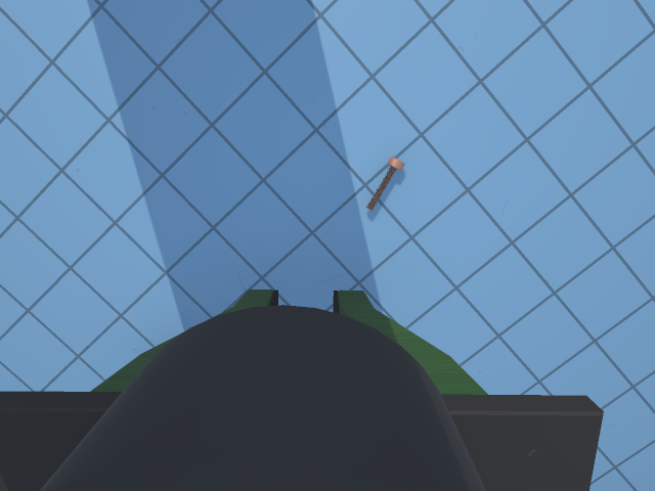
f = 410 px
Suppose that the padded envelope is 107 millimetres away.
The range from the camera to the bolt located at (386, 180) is 150 millimetres.
